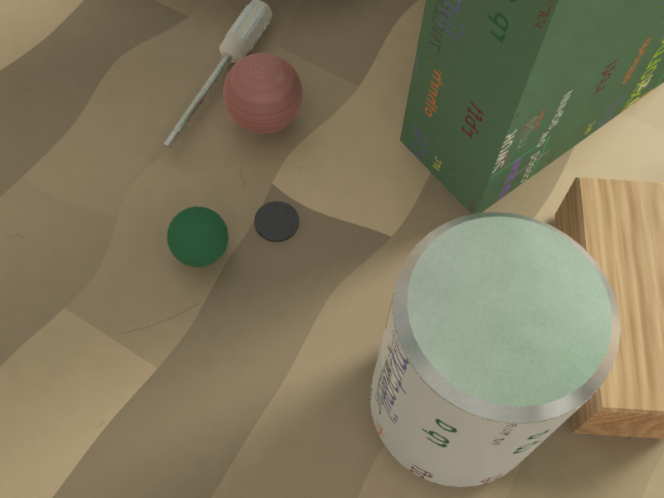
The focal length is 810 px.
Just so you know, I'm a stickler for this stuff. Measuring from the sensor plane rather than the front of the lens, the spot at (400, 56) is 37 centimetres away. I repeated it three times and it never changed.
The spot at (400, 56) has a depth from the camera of 37 centimetres.
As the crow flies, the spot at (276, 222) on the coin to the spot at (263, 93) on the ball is 5 centimetres.
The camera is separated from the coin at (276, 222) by 33 centimetres.
